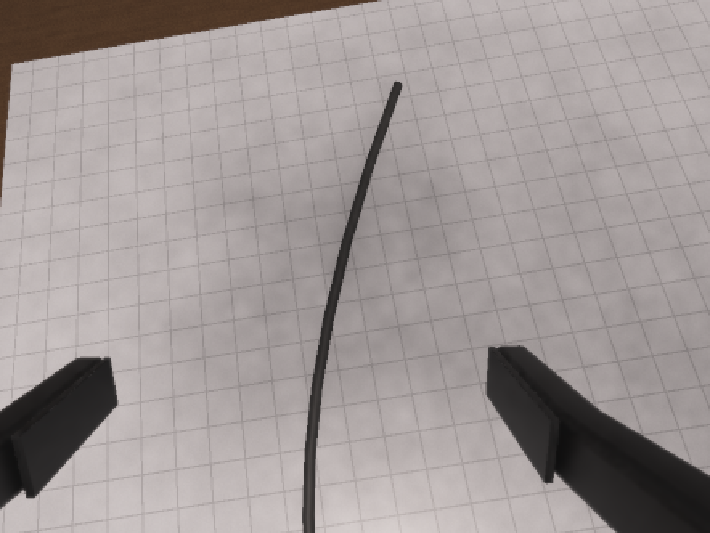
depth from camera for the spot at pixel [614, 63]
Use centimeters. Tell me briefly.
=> I'd estimate 30.6cm.
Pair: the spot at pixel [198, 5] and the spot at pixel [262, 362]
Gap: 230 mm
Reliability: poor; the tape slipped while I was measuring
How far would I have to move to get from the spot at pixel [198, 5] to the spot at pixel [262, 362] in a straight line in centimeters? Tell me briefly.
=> Roughly 168.9cm.
